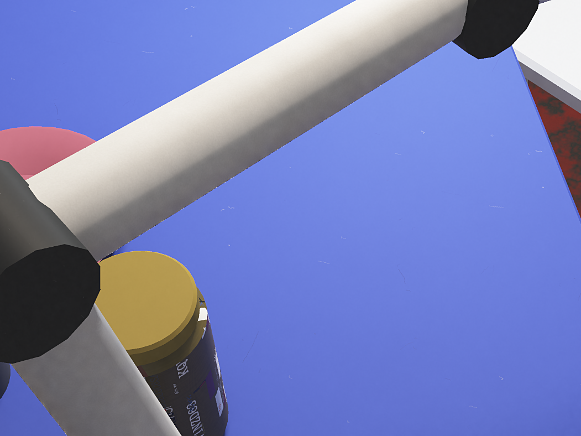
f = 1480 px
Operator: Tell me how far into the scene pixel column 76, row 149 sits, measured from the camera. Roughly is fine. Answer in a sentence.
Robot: Along the camera's viewing axis, pixel column 76, row 149 is 42 in out.
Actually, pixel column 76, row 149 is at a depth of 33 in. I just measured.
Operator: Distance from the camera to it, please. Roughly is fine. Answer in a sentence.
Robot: The camera is separated from pixel column 76, row 149 by 33 in.
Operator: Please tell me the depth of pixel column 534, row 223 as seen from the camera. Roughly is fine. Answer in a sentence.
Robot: The range from the camera to pixel column 534, row 223 is 31 in.
